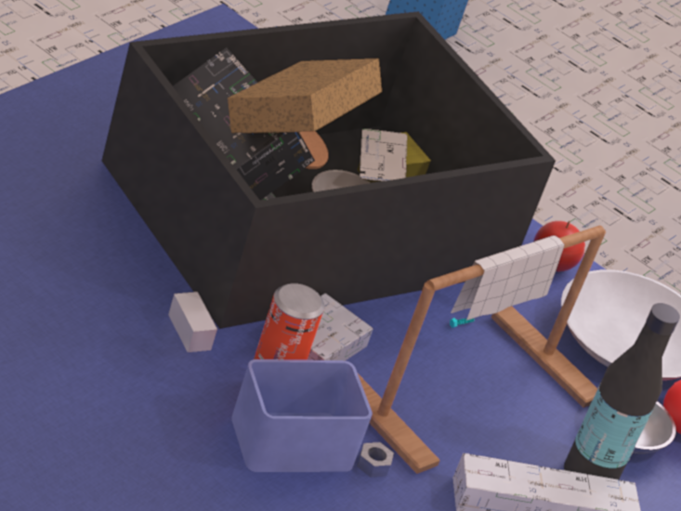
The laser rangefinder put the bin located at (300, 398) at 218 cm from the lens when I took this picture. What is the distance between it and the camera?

218 cm

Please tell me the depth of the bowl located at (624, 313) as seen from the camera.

247 cm

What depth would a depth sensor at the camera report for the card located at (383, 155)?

250 cm

